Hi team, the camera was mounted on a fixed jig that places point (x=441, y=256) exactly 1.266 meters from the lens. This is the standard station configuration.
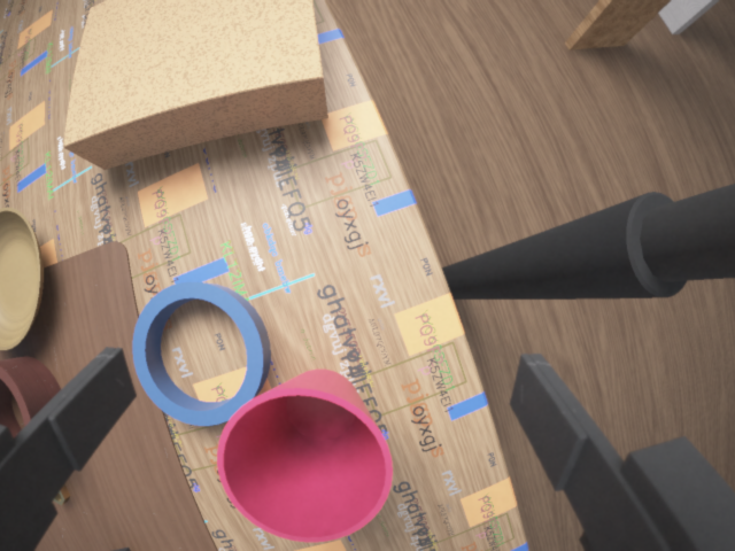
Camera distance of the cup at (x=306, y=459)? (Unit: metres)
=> Depth: 0.247 meters.
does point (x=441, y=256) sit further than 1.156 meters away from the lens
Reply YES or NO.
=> YES
